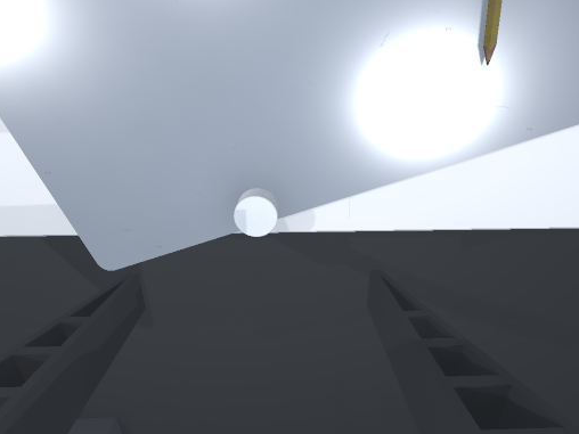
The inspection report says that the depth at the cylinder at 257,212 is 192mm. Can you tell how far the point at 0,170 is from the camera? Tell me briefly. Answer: The range from the camera to the point at 0,170 is 200mm.
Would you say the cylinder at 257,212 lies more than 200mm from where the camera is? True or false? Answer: false
